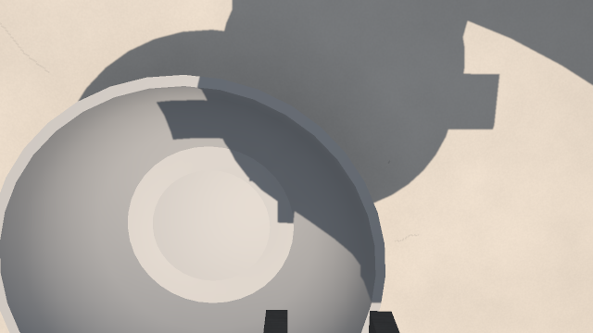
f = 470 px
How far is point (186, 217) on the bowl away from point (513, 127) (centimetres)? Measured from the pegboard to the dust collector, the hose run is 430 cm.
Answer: 13
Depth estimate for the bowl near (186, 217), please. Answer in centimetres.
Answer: 17.8
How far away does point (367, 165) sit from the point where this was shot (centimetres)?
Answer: 18
